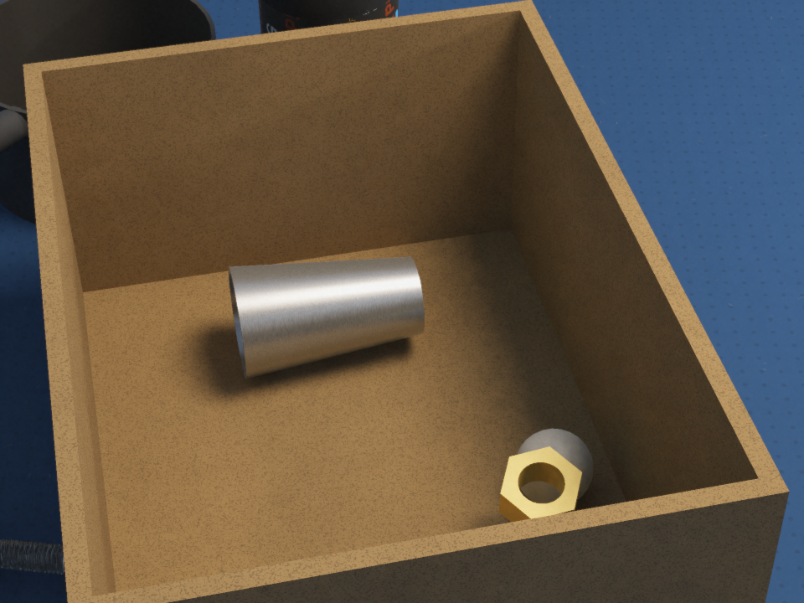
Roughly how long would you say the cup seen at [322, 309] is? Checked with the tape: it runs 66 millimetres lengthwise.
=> 66 millimetres.
